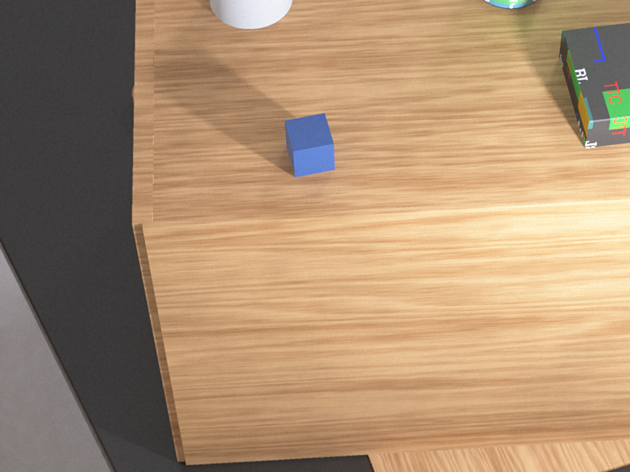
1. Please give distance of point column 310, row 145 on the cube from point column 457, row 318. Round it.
Around 19 cm, point to point.
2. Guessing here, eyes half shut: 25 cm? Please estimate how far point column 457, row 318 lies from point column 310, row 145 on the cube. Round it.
Just about 19 cm.
